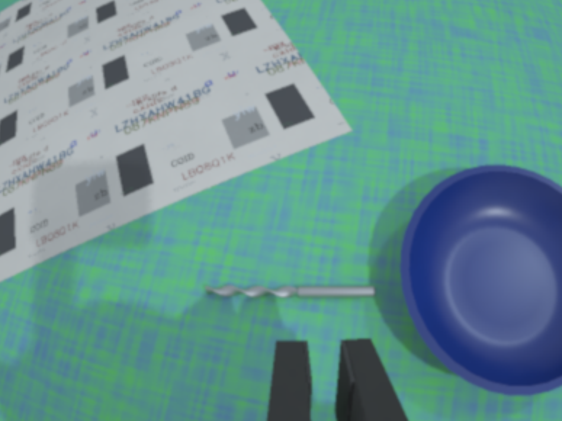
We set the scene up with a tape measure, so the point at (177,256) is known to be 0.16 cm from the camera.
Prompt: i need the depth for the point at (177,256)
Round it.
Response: That 0.16 cm doesn't fit this picture. I'd estimate 0.16 meters.

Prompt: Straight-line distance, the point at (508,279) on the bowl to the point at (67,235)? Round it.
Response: Somewhere around 0.19 meters.

